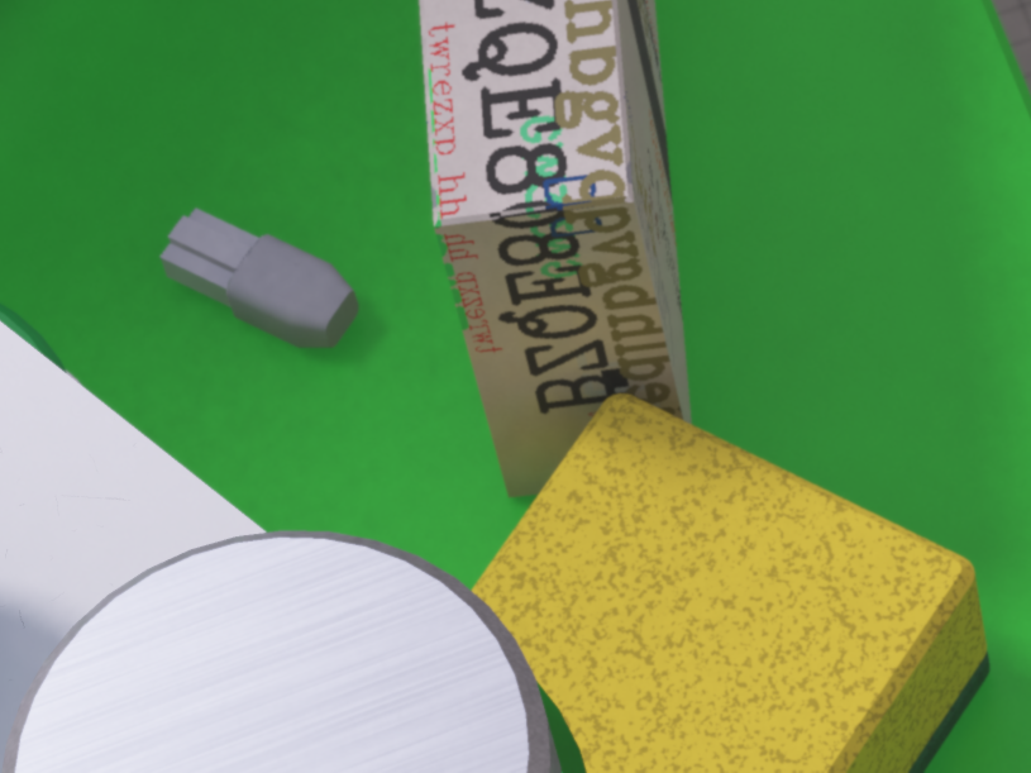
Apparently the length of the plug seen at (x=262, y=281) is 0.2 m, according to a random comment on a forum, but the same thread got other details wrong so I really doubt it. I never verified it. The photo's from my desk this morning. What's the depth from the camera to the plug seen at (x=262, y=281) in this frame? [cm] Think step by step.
True size ≈ 3.7 cm
Edge pixels: (168, 235), (351, 323)
Apparent size = sqrt((351 - 168)^2 + (323 - 235)^2) = 203 px
Focal length ≈ 6910 px
Depth = focal length * true size / apparent size = 6910 * 3.7 / 203 = 125.9 cm
